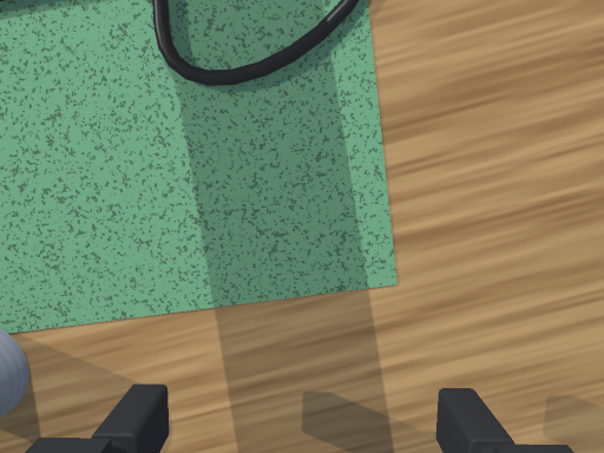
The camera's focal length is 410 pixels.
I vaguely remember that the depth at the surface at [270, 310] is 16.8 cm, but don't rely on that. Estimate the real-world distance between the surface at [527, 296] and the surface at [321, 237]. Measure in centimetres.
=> 8.3
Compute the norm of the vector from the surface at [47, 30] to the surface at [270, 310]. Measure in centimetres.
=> 12.9
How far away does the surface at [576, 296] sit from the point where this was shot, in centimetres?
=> 15.9
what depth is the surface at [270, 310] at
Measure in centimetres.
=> 15.9
